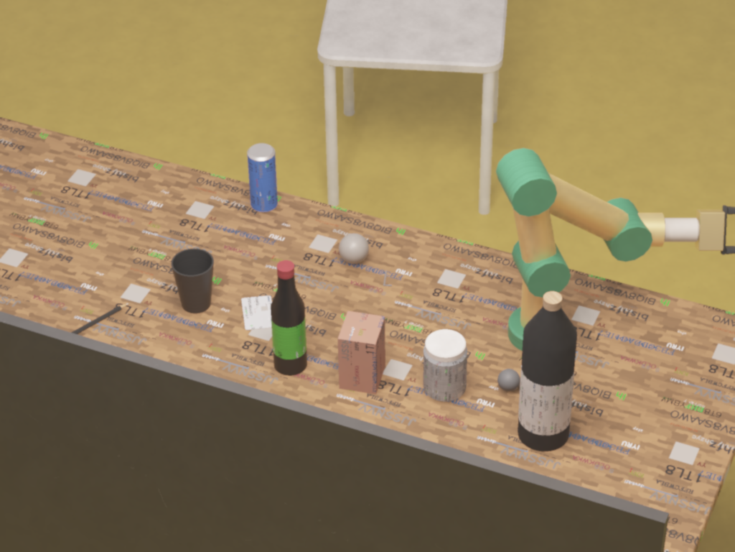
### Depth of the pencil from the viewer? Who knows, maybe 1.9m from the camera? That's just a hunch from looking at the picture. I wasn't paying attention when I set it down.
~3.6m

